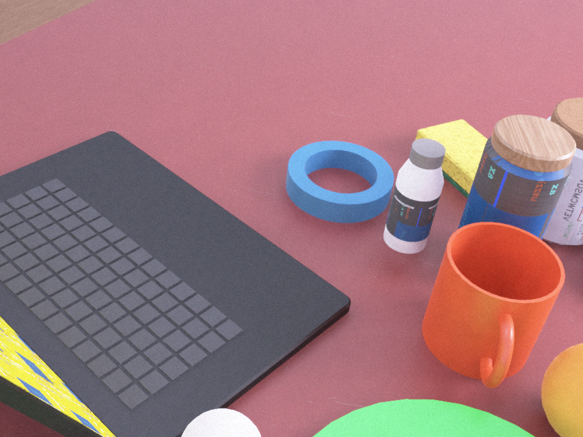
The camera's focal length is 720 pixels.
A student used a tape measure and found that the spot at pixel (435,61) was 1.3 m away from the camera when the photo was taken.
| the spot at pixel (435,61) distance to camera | 1.3 m |
